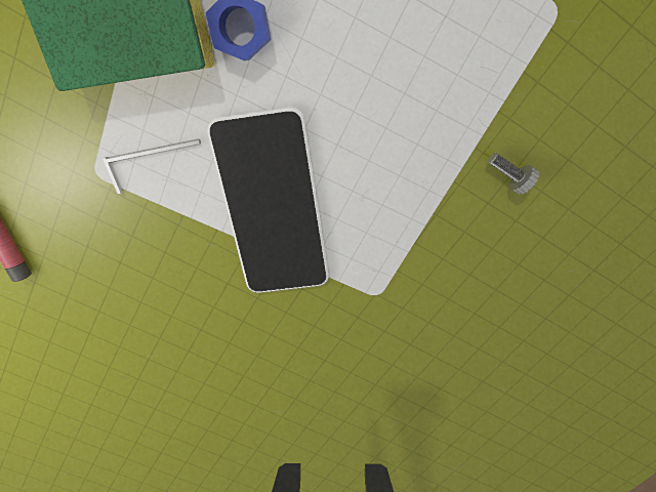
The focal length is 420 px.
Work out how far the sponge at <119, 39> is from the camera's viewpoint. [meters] around 0.282m
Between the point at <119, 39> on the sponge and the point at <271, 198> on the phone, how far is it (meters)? around 0.153m
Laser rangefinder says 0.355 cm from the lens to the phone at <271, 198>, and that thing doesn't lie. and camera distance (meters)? That 0.355 cm doesn't fit this picture. I'd estimate 0.355m.
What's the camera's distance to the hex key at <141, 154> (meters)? around 0.344m
